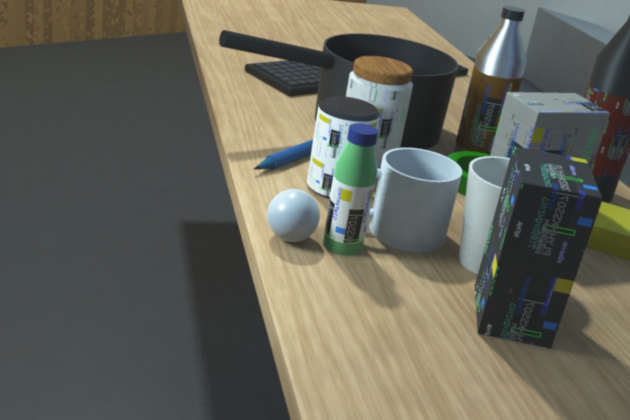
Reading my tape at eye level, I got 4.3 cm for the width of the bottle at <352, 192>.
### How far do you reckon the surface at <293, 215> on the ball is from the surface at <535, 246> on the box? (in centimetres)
Straight line: 25 cm.

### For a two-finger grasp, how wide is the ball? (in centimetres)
5.6 cm

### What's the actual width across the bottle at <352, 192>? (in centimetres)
4.3 cm

